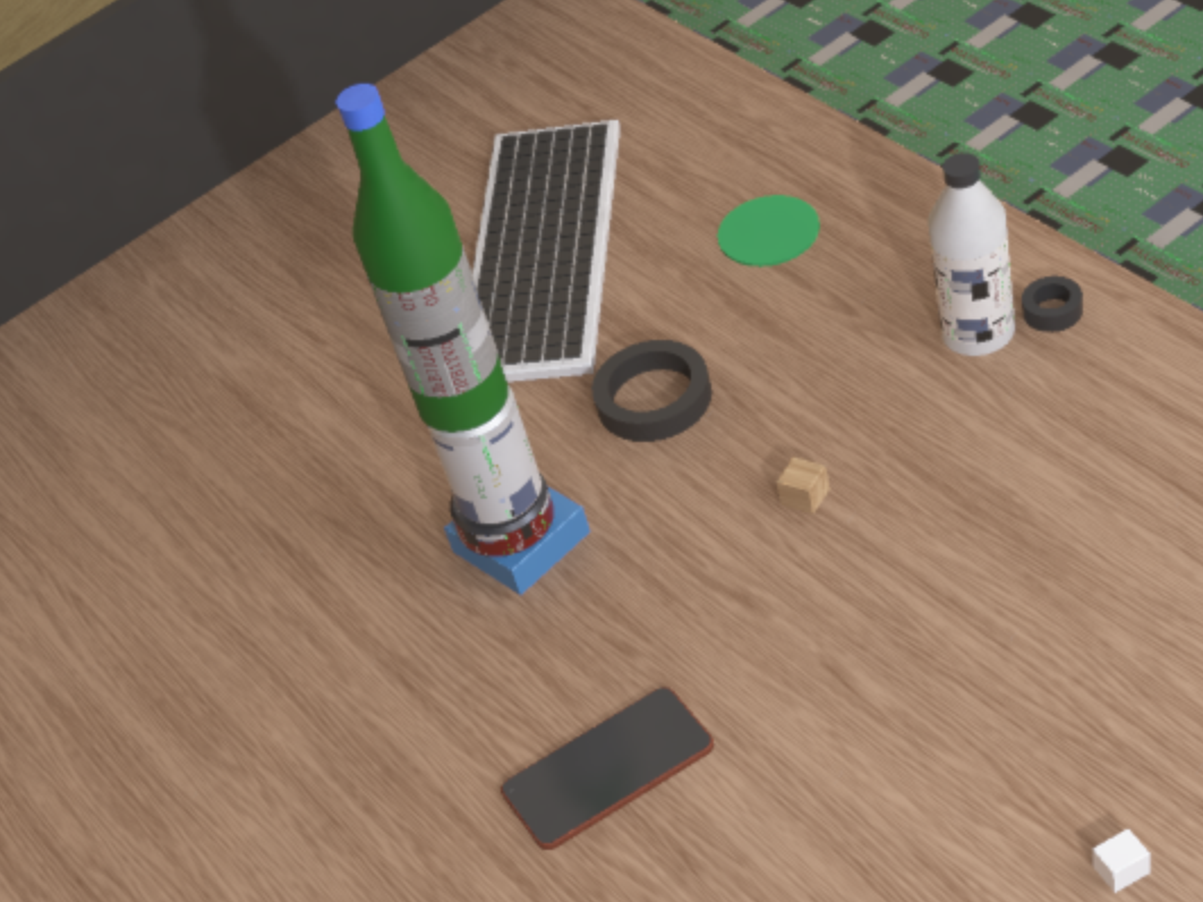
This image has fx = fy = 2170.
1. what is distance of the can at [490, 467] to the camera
1.75 m
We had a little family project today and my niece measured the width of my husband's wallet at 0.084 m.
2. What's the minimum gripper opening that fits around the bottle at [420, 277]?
0.08 m
